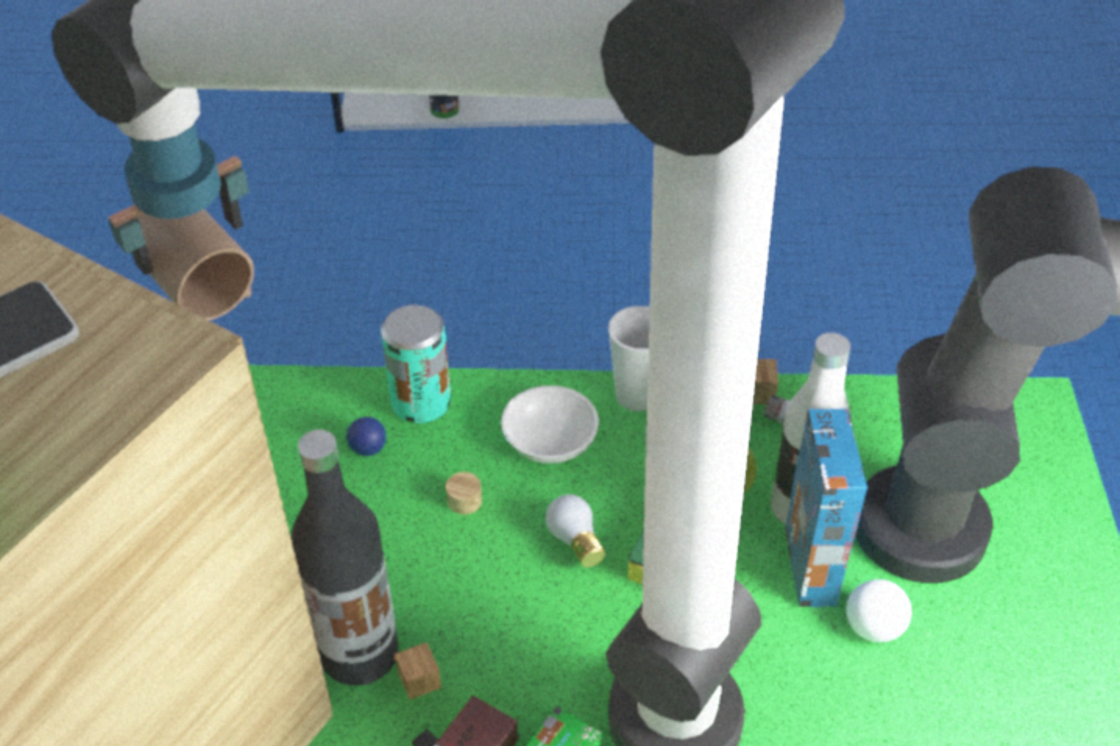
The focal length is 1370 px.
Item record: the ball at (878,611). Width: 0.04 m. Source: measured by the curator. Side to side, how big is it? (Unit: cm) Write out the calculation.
Real span = 4.0 cm (given)
Answer: 4.0 cm
